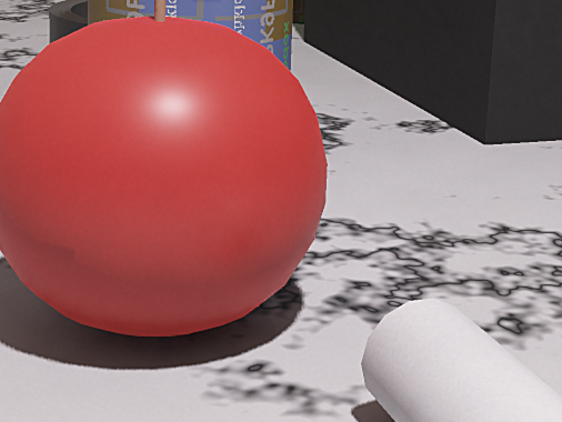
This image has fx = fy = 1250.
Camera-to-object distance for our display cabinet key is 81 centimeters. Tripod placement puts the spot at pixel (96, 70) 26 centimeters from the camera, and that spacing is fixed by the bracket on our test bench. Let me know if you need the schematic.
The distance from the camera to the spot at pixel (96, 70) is 26 centimeters.
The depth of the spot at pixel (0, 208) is 27 centimeters.
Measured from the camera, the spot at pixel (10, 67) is 56 centimeters away.
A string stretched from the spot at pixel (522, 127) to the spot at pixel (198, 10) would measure 13 centimeters.
